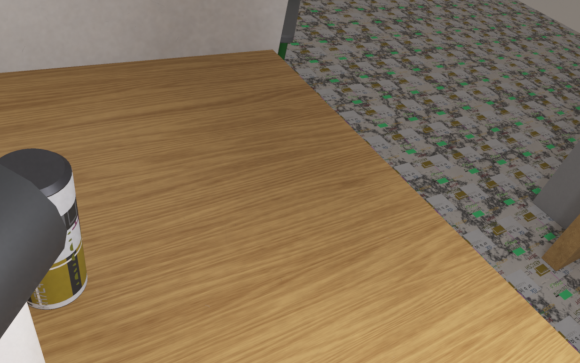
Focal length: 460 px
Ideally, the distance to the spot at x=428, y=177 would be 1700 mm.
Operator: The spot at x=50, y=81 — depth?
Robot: Close to 615 mm.
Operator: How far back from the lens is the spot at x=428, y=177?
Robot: 1923 mm or so.
